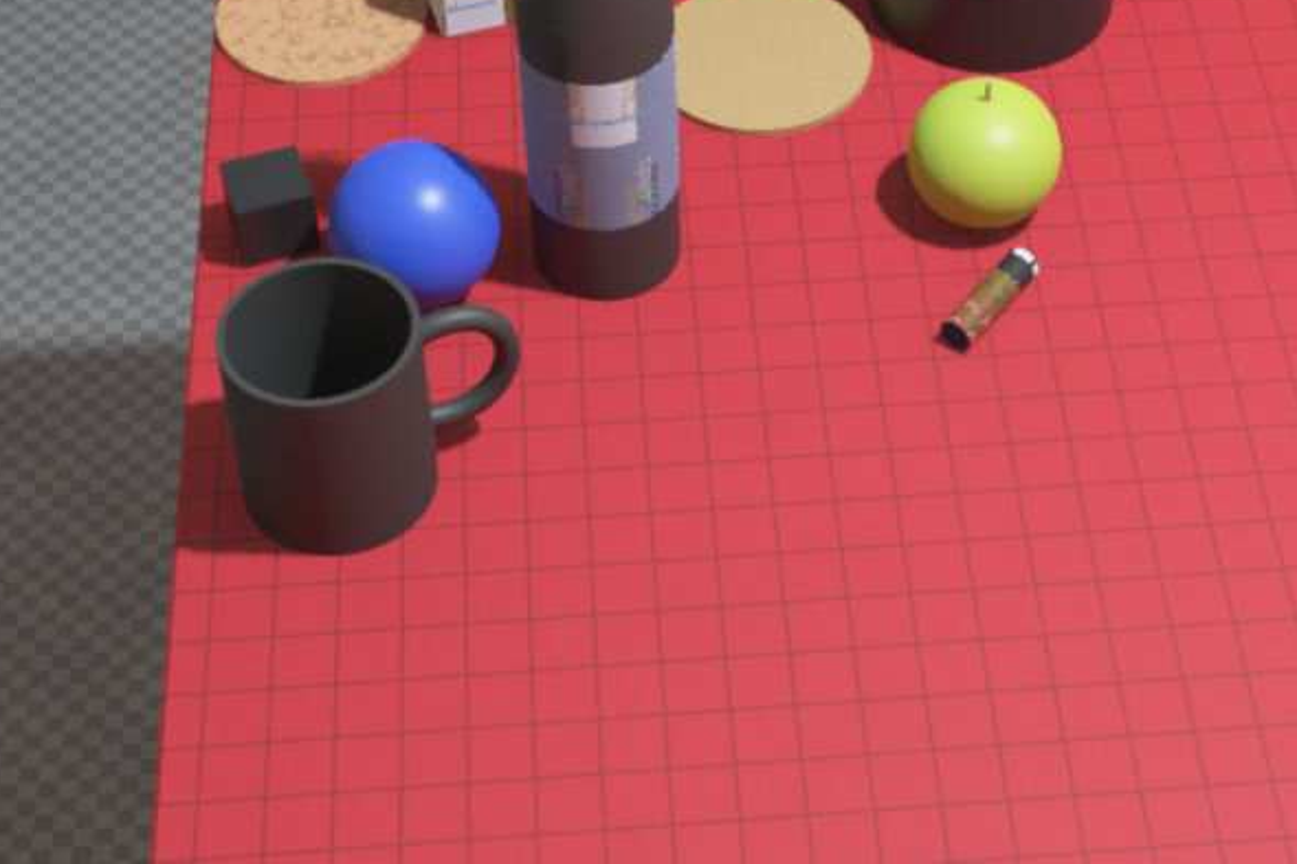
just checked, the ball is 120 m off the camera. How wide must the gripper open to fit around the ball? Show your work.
120 m can't be right, so I'll go by the picture.
Distance from the camera ≈ 115.6 cm
Edge pixels: (346, 172), (489, 262)
Size in pixels = √((489 − 346)² + (262 − 172)²) = 169 px
Focal length ≈ 3000 px
True size = distance from the camera × size in pixels / focal length = 115.6 × 169 / 3000 = 6.5 cm
